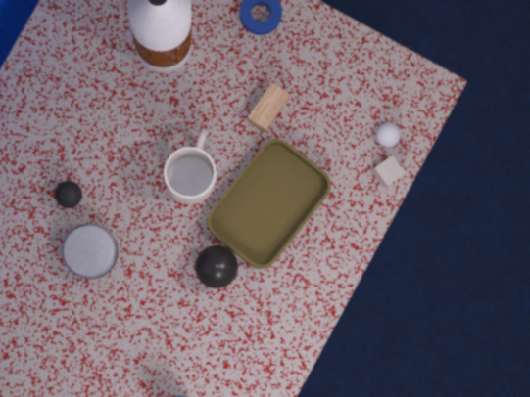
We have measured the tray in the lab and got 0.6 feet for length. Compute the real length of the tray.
0.6 feet
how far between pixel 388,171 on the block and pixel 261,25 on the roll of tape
1 foot
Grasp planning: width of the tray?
0.4 feet
